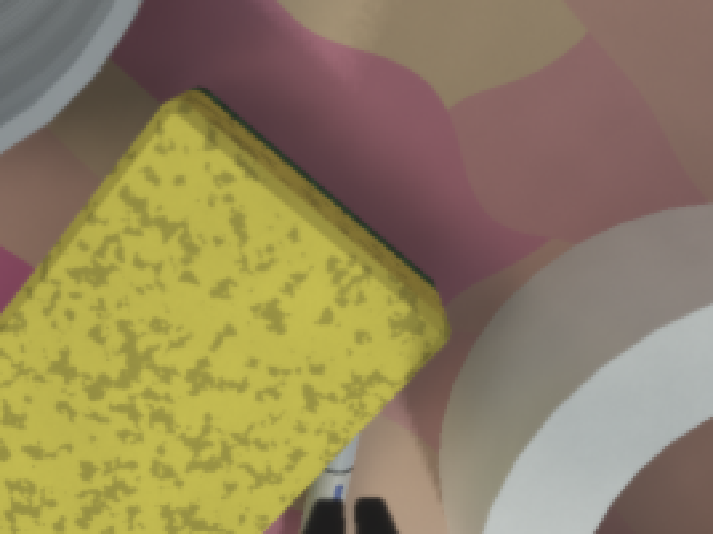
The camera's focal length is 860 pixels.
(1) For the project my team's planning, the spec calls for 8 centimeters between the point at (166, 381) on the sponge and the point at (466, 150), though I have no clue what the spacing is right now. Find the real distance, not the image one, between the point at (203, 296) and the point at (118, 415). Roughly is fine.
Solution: 3 centimeters
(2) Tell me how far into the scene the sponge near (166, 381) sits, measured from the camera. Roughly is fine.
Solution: 15 centimeters
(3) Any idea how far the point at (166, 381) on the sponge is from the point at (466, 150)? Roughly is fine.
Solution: 7 centimeters
